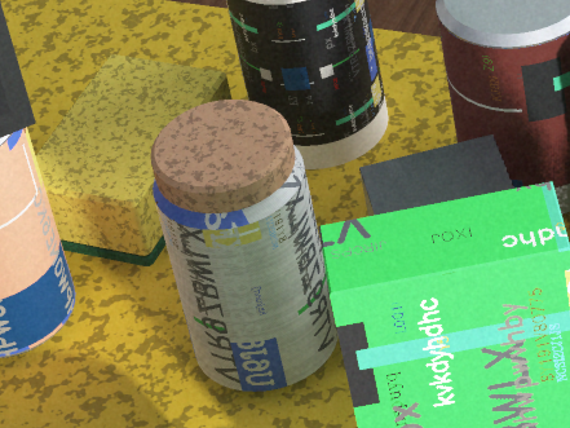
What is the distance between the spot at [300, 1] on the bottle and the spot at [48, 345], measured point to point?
19.6 cm.
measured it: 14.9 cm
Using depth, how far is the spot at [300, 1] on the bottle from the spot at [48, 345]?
14.9 cm.
